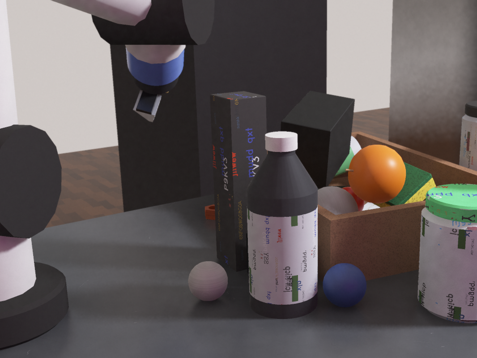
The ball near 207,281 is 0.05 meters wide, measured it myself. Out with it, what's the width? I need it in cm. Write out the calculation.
Physical span = 5.0 cm (given)
Answer: 5.0 cm
